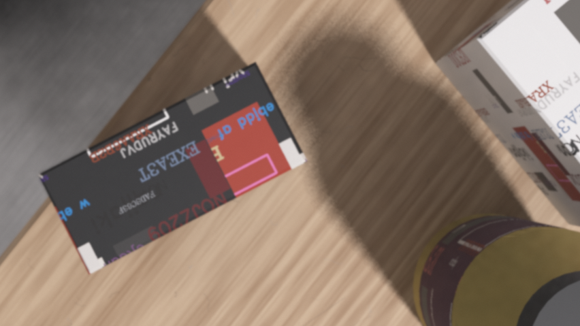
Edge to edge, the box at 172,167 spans 0.028 meters.
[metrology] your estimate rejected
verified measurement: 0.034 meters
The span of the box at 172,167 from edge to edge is 0.034 meters.
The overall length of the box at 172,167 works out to 0.074 meters.
